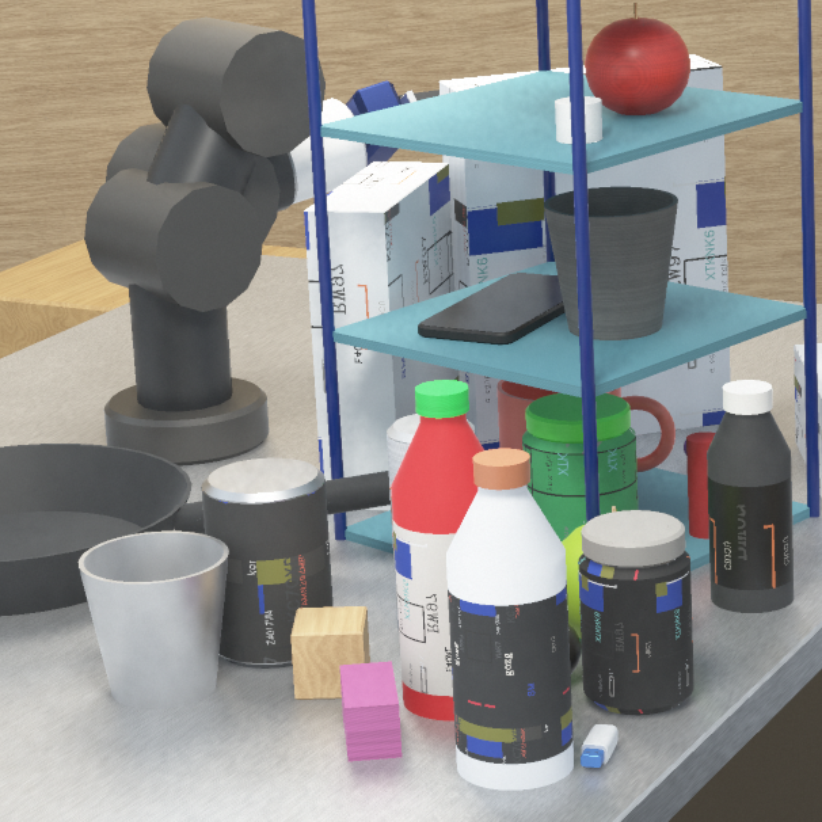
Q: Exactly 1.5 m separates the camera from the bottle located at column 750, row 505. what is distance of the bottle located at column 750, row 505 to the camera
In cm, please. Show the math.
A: Distance from the camera ≈ 150.0 cm, as given
So the depth is 150.0 cm.
